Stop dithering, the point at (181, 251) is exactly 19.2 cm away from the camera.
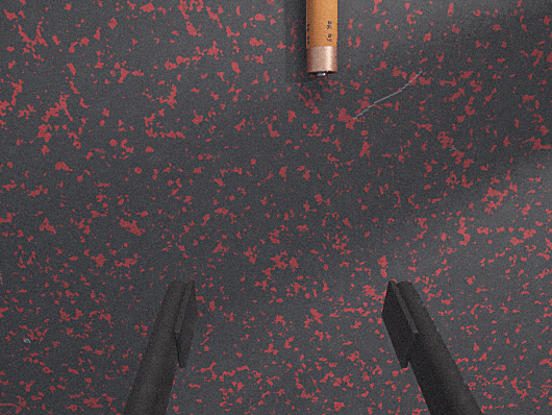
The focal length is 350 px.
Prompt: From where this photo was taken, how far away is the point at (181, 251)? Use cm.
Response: 19.2 cm

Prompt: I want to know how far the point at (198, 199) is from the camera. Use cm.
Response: 18.5 cm

